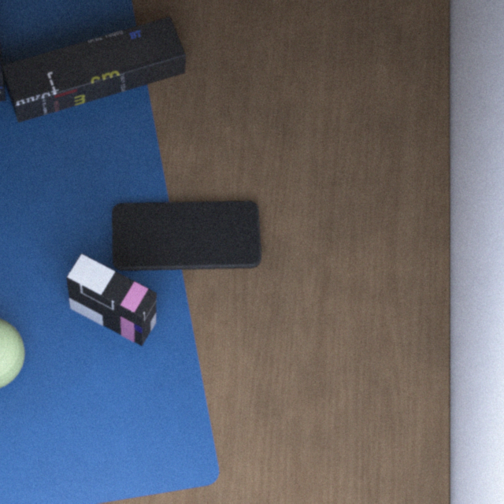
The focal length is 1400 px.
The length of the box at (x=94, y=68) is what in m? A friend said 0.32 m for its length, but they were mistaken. 0.18
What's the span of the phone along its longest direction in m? 0.14
